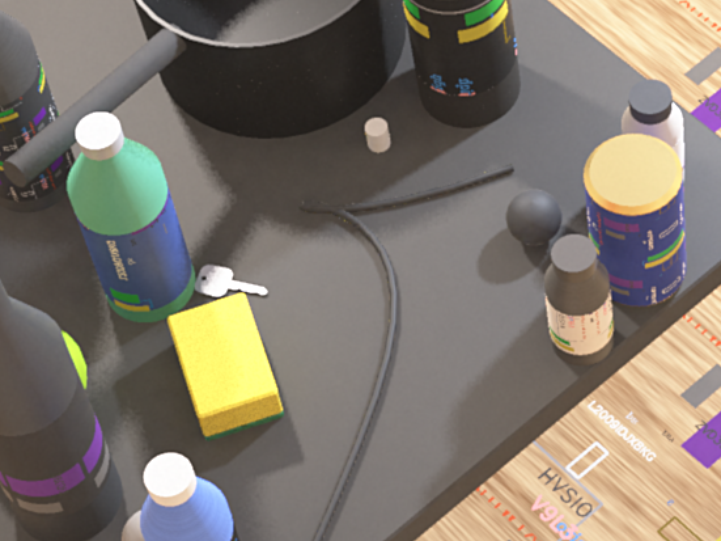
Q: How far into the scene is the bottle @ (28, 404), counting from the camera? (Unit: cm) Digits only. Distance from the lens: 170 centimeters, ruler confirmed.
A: 170
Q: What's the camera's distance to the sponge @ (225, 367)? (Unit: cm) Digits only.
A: 187
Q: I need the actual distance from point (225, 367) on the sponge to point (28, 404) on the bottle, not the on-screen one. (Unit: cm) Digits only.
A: 21
